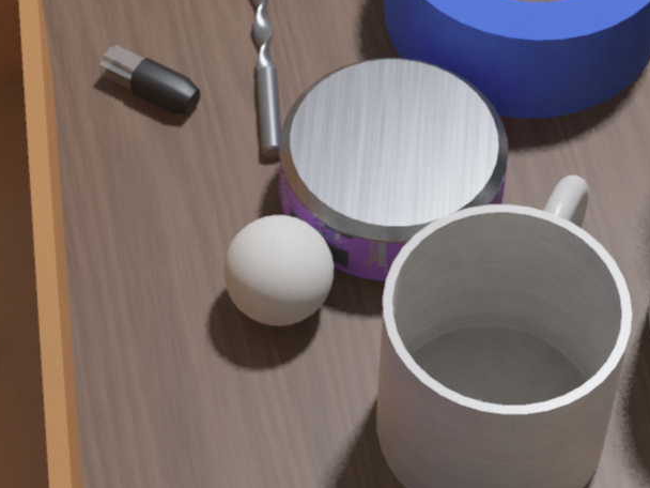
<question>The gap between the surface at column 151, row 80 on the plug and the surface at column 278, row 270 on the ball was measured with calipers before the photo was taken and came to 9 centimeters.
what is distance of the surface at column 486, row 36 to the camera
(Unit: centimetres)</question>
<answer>63.9</answer>
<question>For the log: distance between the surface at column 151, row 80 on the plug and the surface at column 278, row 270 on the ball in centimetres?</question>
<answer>9</answer>
